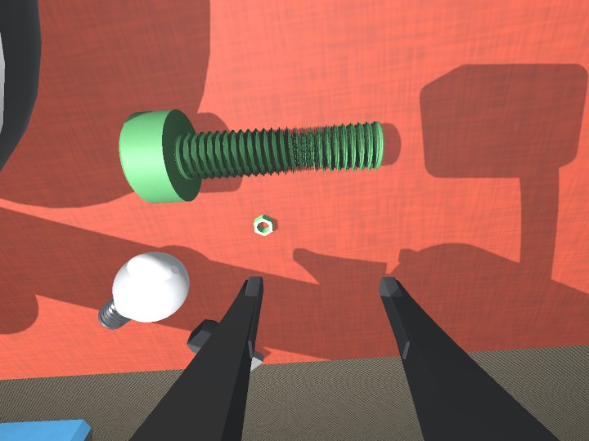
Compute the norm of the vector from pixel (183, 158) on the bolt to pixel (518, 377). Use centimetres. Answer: Around 236.4 cm, point to point.
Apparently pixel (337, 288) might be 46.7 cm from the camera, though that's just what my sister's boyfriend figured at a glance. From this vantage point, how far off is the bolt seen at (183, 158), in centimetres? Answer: I'd estimate 11 cm.
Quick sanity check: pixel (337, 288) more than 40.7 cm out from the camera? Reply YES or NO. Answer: NO.
